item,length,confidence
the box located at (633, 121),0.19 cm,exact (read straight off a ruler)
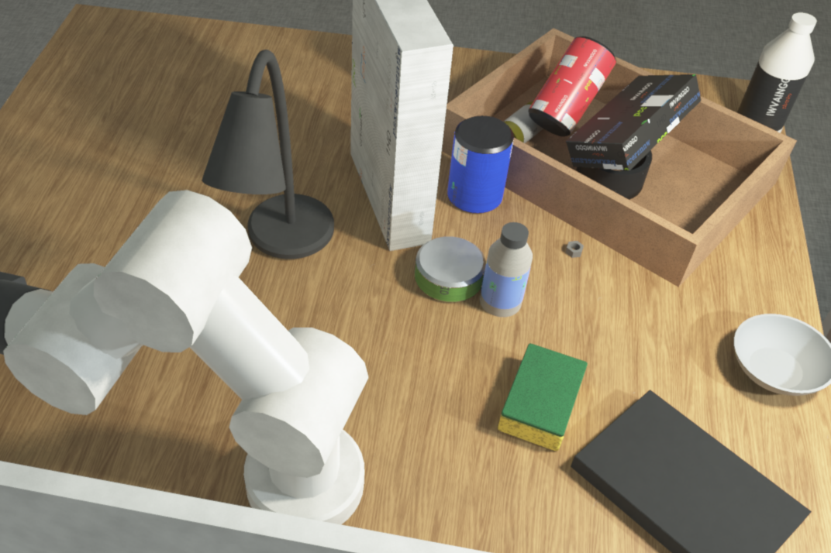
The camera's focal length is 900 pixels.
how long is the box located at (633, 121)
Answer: I think there's been a mix-up: it looks like 0.19m, not 0.19 cm.
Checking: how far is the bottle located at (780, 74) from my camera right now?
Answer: 1.209m
